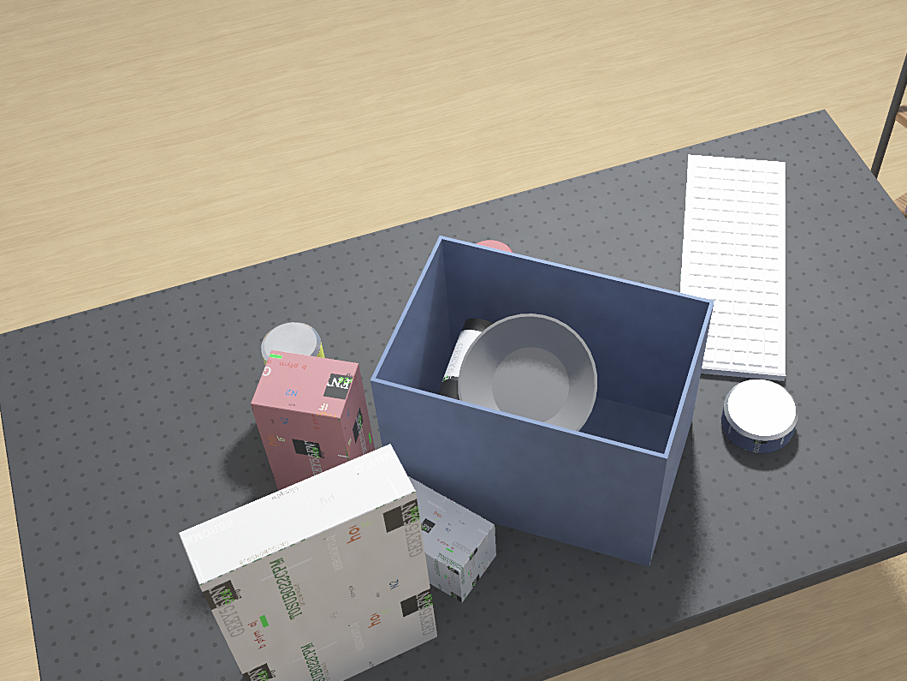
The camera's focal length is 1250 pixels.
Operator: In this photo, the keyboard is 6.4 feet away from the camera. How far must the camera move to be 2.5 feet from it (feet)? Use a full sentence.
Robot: That comes to 3.9 feet.
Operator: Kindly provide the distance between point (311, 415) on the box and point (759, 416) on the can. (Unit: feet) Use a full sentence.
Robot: In the real scene, point (311, 415) on the box and point (759, 416) on the can are separated by 2.1 feet, point to point.
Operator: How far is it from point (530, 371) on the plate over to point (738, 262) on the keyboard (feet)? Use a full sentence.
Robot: A string stretched from point (530, 371) on the plate to point (738, 262) on the keyboard would measure 1.6 feet.
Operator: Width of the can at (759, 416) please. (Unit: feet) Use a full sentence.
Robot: In reality, the can at (759, 416) is 0.3 feet wide.
